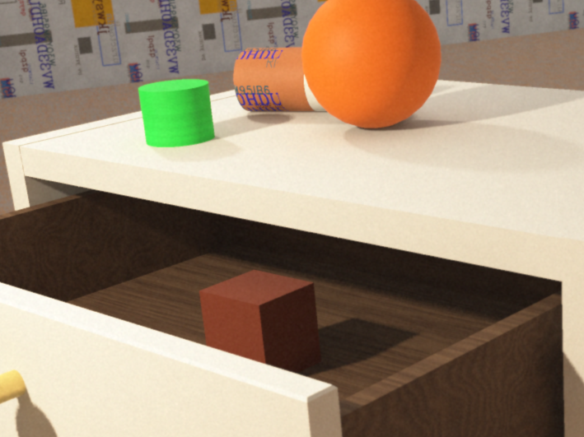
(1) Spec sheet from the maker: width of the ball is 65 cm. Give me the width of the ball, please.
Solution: It looks closer to 65 mm, so I'd double-check that 65 cm.
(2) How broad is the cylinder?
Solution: 33 mm.
